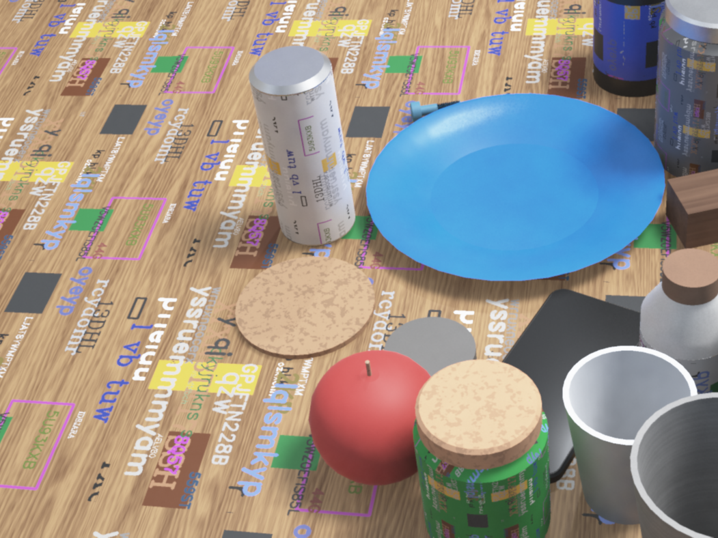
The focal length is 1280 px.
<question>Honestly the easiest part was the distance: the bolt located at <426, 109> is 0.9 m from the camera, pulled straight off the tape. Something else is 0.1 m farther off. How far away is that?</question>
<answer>1 m</answer>
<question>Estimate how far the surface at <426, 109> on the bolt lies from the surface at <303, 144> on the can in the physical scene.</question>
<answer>0.165 m</answer>
